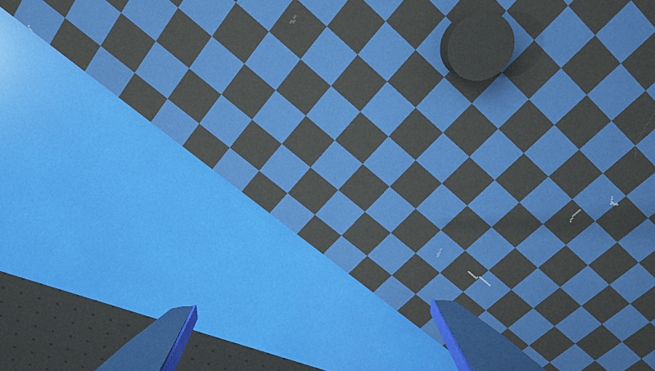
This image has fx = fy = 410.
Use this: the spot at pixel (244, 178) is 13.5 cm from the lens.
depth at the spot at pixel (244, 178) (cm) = 13.5
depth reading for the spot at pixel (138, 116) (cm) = 13
